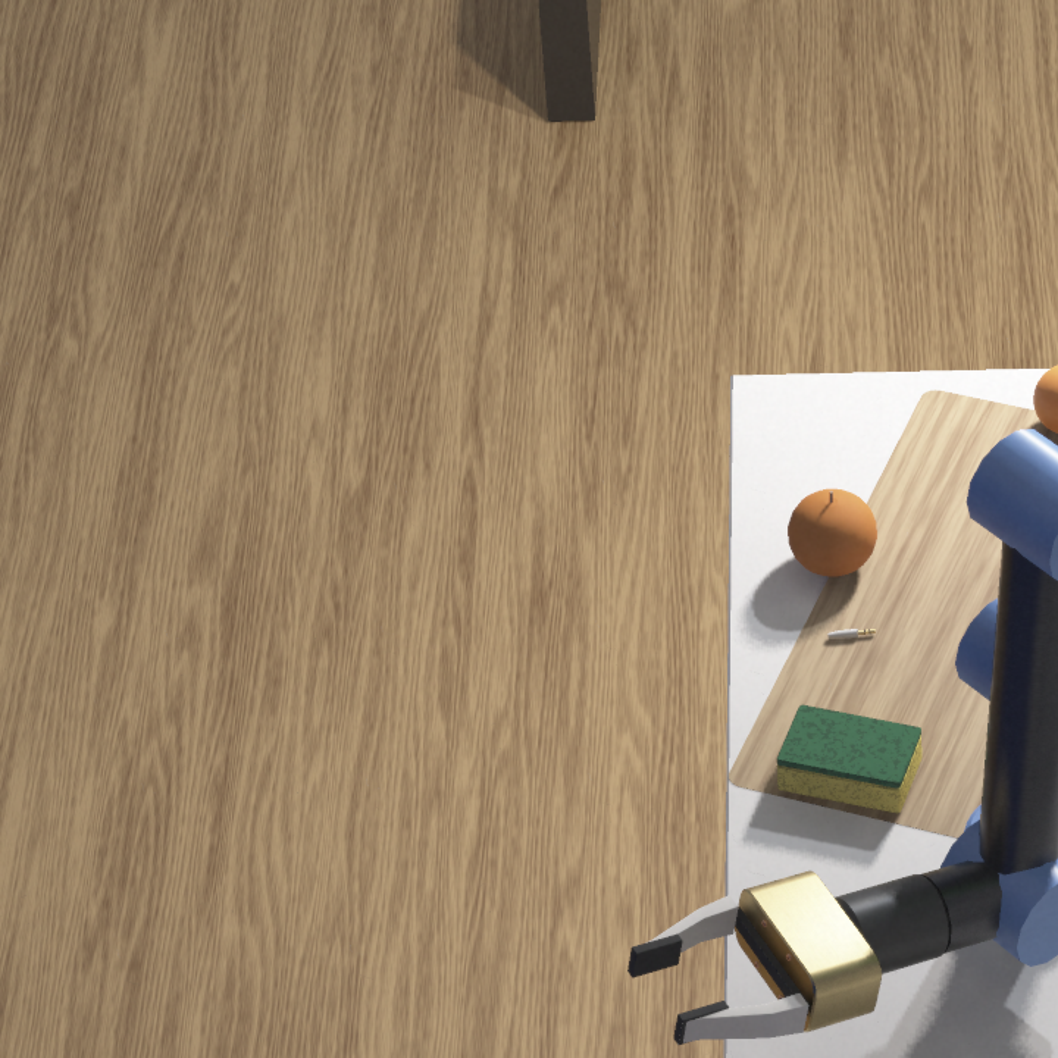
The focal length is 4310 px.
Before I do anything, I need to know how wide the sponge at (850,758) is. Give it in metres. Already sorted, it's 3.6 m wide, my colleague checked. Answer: Roughly 0.07 m. The 3.6 m figure must have the wrong number or unit.
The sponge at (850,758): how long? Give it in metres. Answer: about 0.1 m
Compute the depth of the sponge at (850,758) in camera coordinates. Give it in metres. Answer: about 3.13 m
